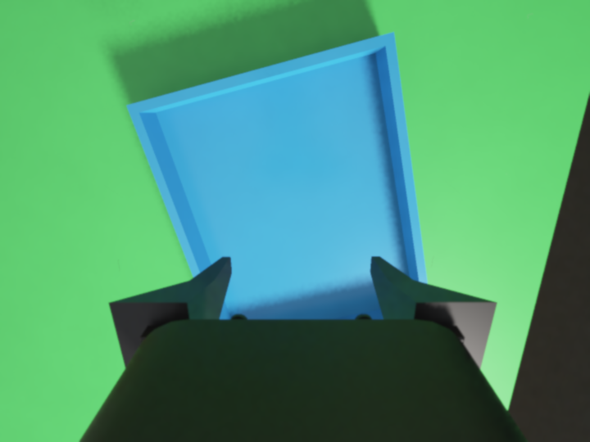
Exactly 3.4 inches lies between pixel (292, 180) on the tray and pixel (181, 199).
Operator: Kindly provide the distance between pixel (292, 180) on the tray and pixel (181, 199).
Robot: 3.4 inches
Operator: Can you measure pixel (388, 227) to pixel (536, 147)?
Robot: around 5 inches
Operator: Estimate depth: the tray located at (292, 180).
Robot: around 10.2 inches
